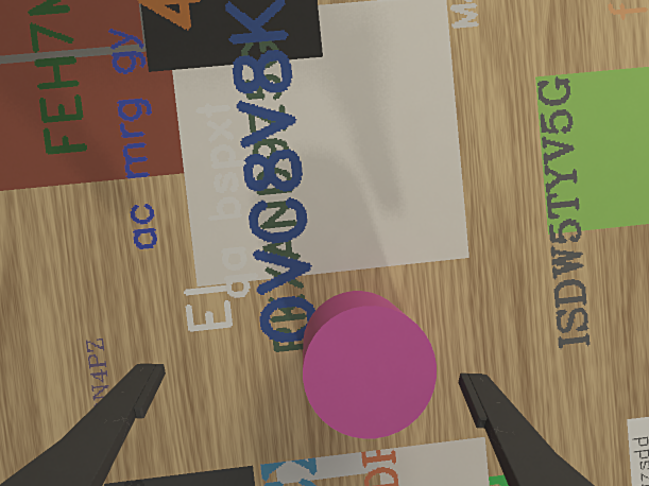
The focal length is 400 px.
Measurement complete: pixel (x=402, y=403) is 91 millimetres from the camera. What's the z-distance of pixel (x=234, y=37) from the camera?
108 millimetres.
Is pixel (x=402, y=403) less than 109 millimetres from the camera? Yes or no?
yes
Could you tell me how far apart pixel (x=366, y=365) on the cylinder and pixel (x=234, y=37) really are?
92 millimetres
